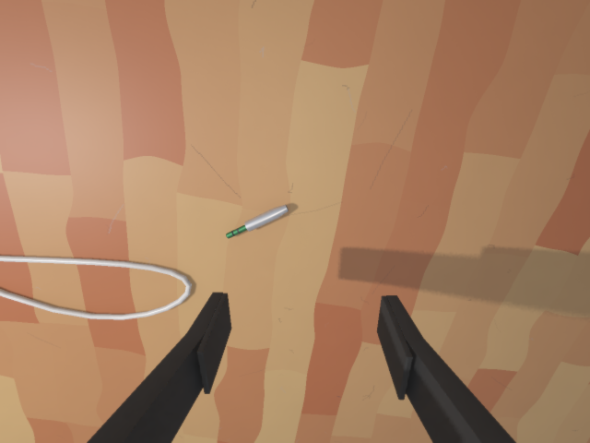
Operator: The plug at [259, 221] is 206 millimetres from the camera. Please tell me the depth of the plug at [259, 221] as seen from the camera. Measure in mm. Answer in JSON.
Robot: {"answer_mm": 206}
